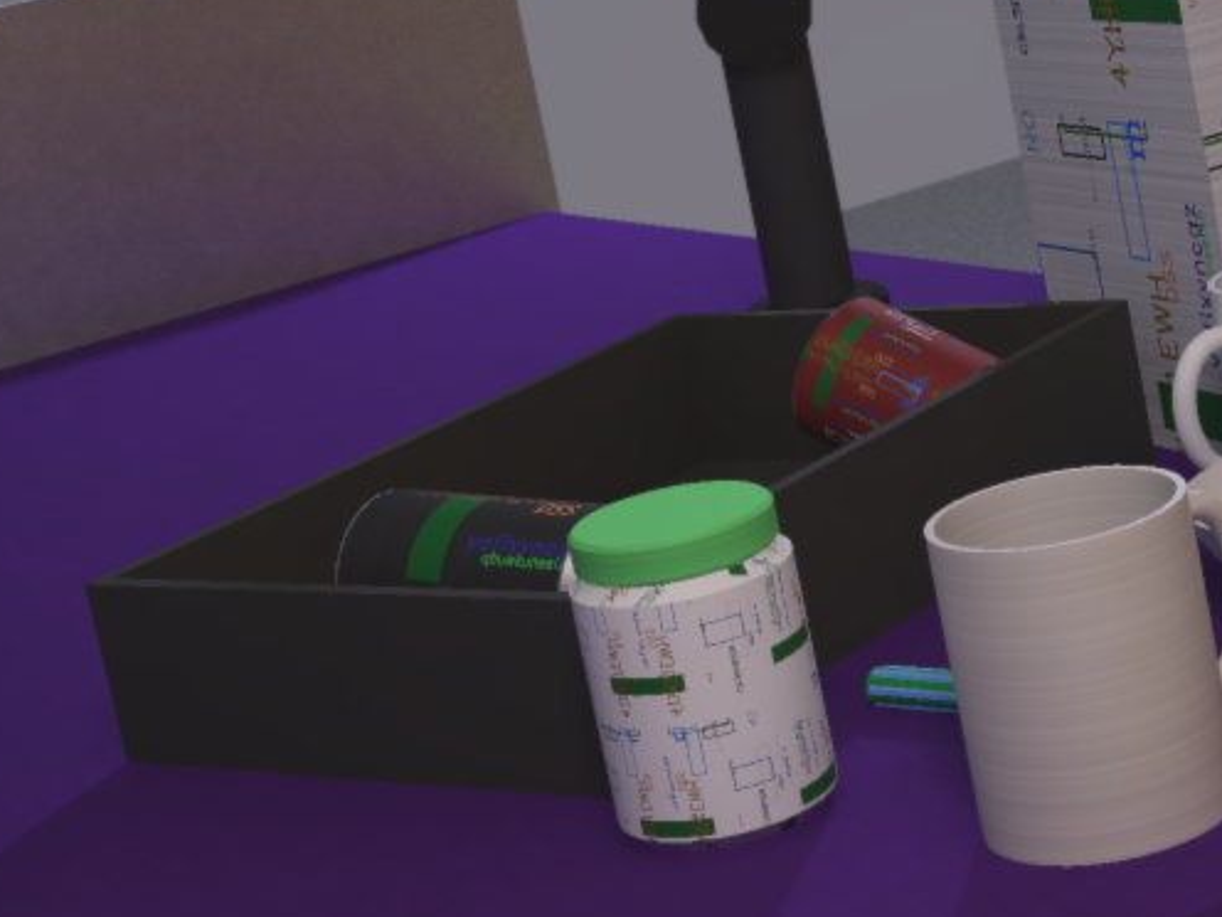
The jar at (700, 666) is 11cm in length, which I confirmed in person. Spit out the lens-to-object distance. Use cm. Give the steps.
Actual size: about 11.0 cm (as stated)
Opposite edges: (663, 488), (737, 843)
Size in pixels = sqrt((737 - 663)^2 + (843 - 488)^2) = 363 px
Focal length: about 3350 px
Distance = focal length * actual size / size in pixels = 3350 * 11.0 / 363 = 101.5 cm
